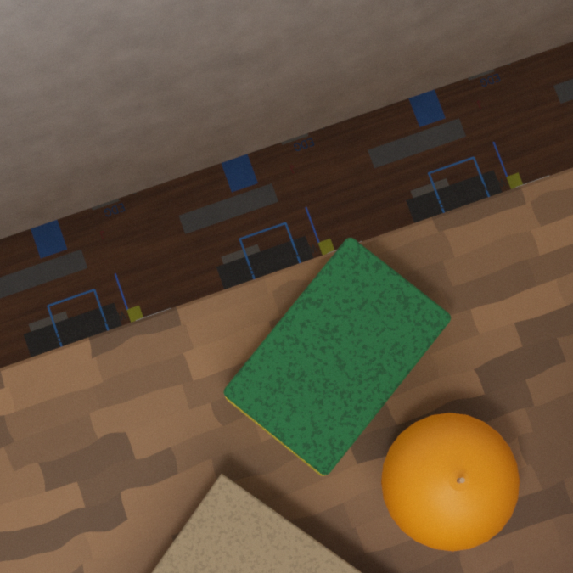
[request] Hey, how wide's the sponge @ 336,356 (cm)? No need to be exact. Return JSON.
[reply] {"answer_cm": 7}
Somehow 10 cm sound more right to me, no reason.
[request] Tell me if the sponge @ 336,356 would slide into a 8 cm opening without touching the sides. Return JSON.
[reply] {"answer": true}
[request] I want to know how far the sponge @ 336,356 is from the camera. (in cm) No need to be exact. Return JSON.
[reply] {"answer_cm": 65}
